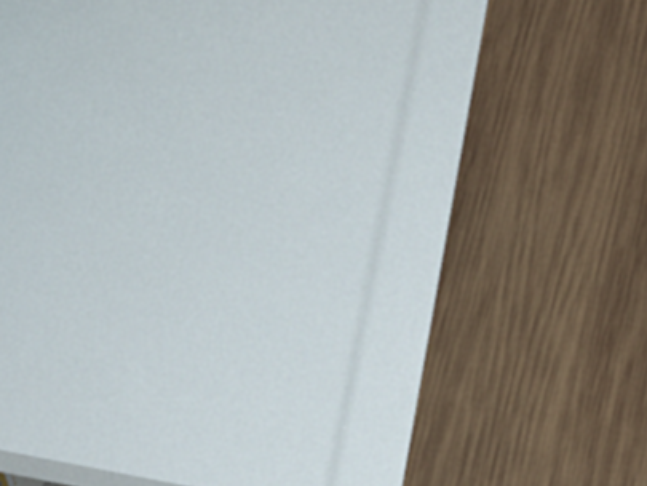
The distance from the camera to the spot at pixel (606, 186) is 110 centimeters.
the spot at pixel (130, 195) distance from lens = 48.7 centimeters
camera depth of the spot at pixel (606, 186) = 110 centimeters
